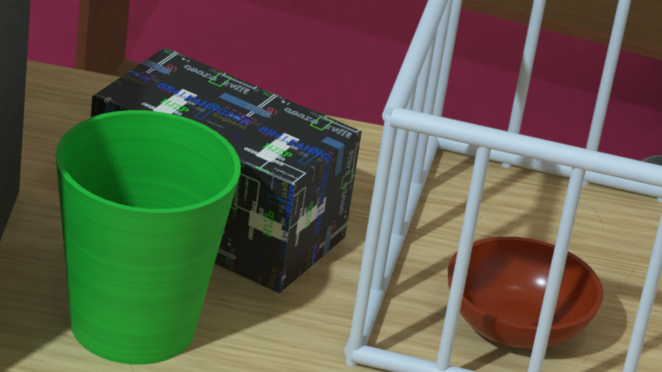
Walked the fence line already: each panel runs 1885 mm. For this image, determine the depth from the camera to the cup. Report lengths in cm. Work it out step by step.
True size ~ 12.5 cm
Opposite edges: (143, 110), (165, 359)
Size in pixels = sqrt((165 - 143)**2 + (359 - 110)**2) = 250 px
Focal length ~ 2440 px
Distance from the camera = focal length * true size / size in pixels = 2440 * 12.5 / 250 = 122.0 cm
